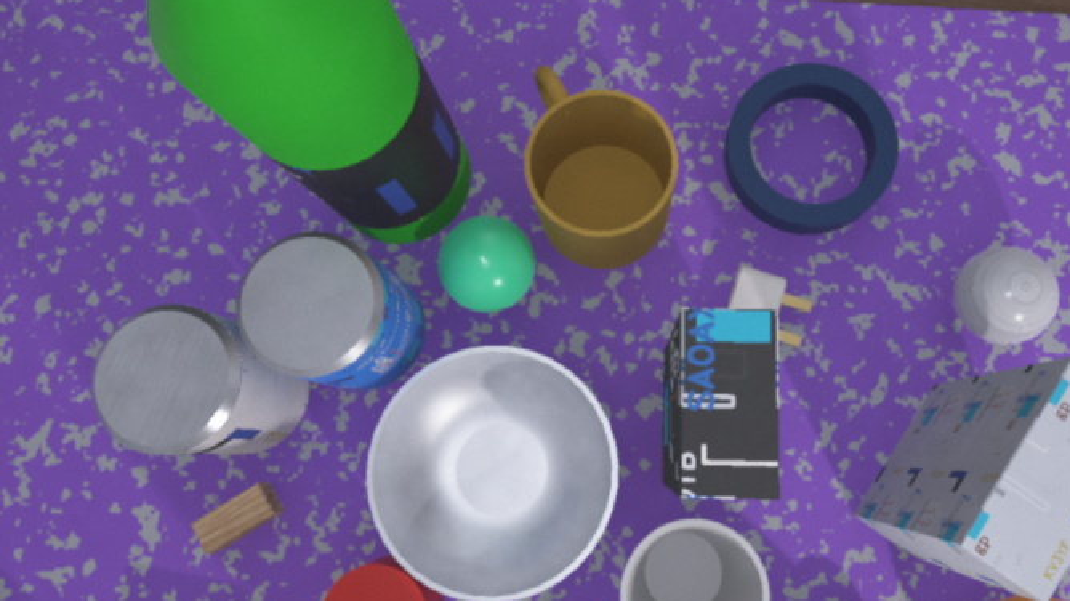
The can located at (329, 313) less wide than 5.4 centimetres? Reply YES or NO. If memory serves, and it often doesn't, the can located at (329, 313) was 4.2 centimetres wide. NO.
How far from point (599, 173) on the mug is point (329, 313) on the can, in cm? Looks like 19.7 centimetres.
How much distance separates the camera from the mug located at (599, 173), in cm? Roughly 57.9 centimetres.
